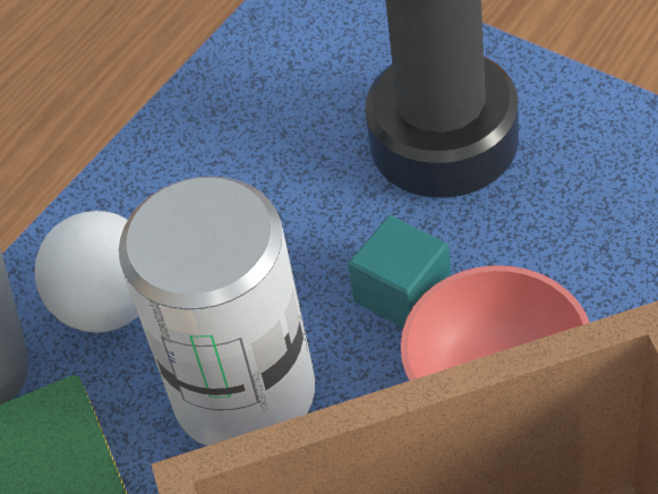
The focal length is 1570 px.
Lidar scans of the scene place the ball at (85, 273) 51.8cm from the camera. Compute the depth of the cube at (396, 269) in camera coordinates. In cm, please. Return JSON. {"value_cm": 52.1}
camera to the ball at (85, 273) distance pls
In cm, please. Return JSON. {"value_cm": 51.8}
